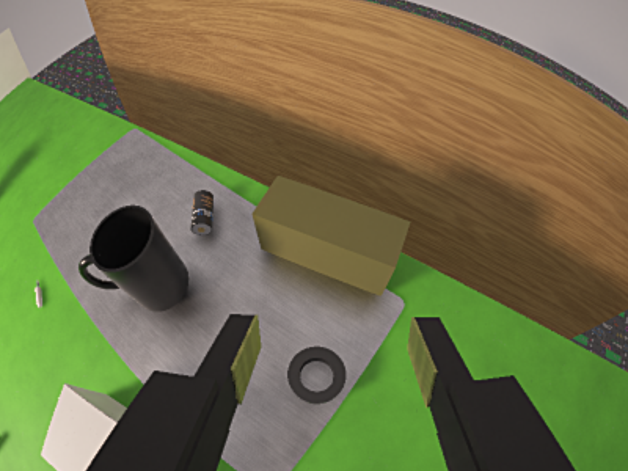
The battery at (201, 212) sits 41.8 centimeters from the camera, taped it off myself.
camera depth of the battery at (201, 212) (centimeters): 41.8
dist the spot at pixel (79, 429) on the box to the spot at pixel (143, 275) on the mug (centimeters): 17.8
